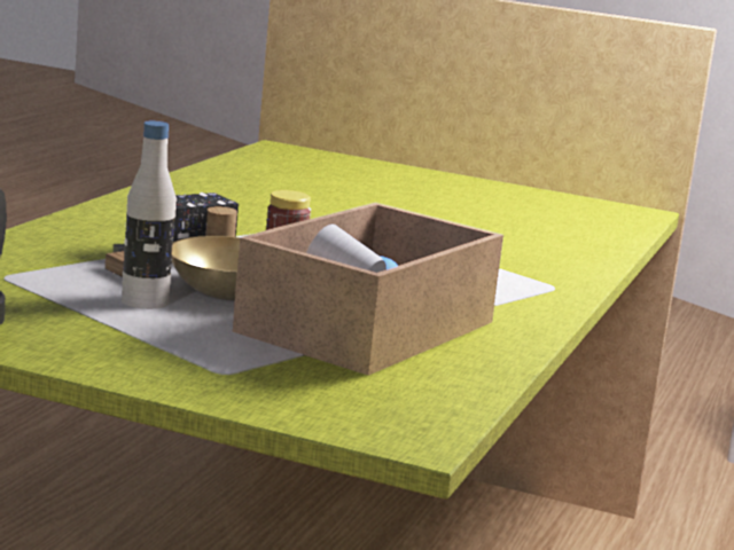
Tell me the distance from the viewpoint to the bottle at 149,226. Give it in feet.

6.1

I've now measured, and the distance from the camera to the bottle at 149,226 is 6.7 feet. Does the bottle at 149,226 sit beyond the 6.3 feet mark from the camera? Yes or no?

yes

